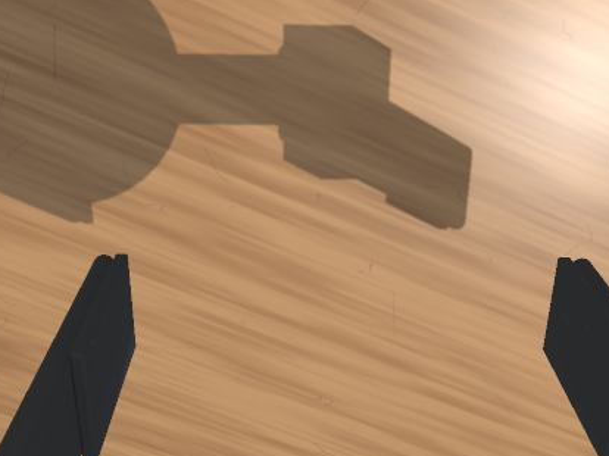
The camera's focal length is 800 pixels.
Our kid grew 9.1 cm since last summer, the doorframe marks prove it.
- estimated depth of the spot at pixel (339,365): 21.9 cm
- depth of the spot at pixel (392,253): 20.6 cm
